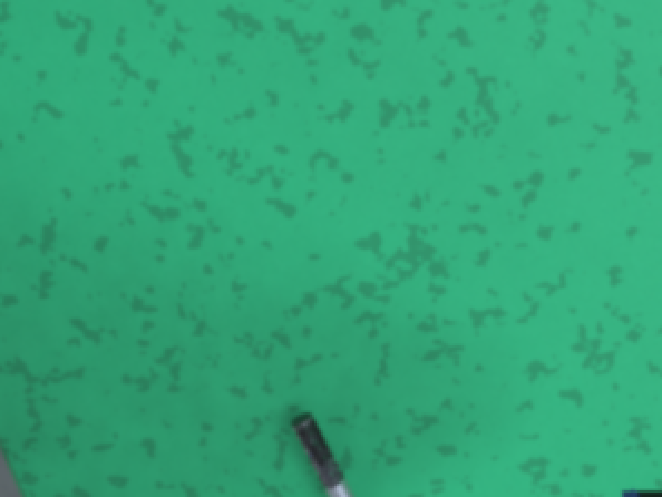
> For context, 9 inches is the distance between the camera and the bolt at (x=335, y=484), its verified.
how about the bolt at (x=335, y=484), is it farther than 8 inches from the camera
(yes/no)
yes
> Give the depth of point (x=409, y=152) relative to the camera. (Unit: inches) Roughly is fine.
8
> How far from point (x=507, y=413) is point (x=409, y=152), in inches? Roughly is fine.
2
